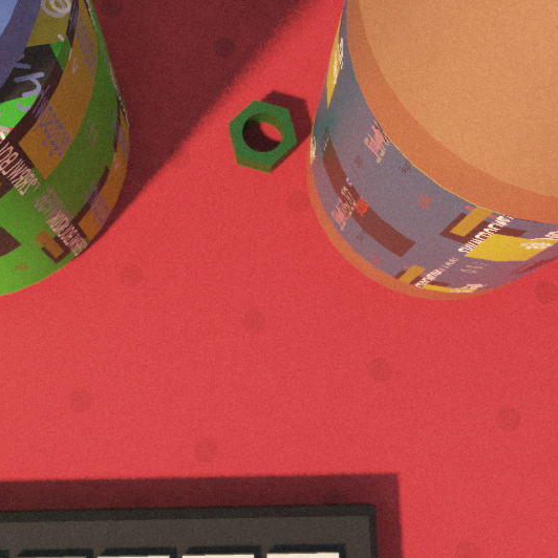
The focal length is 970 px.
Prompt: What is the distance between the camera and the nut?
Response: About 0.256 meters

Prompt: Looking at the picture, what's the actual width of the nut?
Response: About 0.016 meters

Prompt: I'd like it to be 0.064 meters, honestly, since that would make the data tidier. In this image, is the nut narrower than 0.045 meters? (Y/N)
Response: Y

